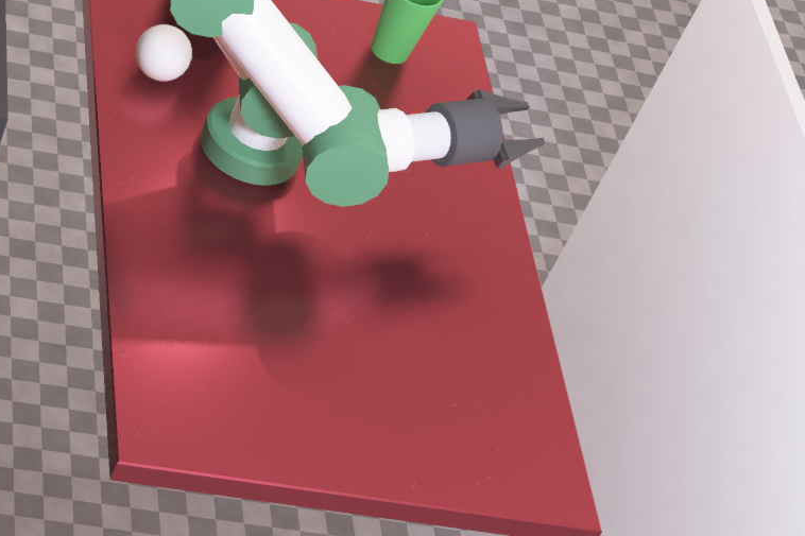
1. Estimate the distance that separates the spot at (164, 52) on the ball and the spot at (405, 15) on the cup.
Approximately 0.33 m.
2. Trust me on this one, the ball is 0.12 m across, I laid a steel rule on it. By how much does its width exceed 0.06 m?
0.06 m.
